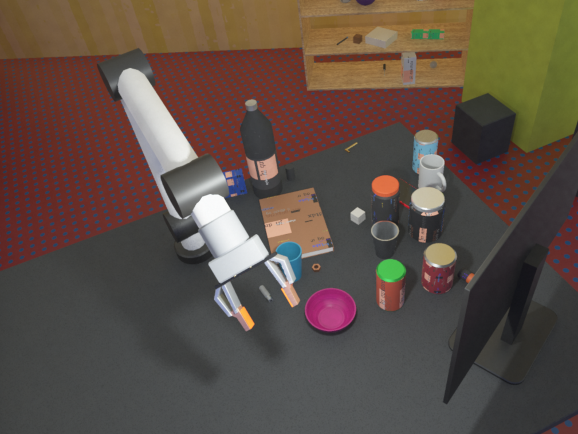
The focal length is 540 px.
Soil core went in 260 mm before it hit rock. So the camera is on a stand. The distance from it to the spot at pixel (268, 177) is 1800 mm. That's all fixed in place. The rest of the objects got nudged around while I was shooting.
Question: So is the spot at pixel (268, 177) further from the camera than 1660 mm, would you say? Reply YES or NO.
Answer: YES.

